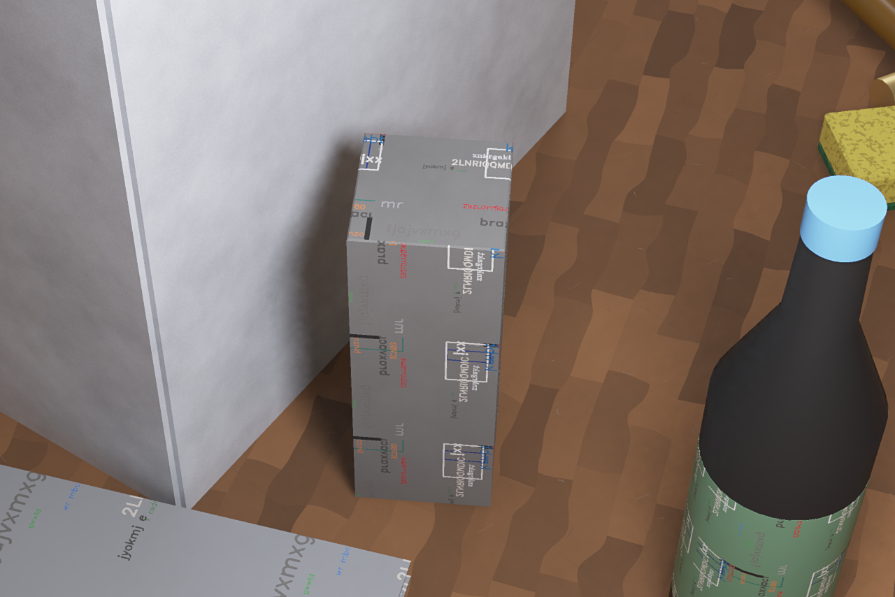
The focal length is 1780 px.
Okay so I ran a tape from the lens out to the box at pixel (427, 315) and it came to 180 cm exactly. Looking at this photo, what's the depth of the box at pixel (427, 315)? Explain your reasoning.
Distance = 180.0 cm (from the question)
No estimate is needed, so the answer is 180.0 cm.
